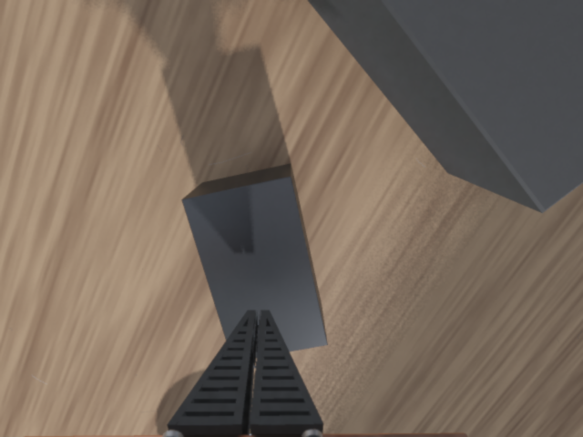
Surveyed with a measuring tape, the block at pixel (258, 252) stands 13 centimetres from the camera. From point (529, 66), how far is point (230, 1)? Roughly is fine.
10 centimetres
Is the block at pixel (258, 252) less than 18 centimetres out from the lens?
yep
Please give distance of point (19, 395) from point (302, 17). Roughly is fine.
23 centimetres
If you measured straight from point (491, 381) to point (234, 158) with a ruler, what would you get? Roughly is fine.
17 centimetres
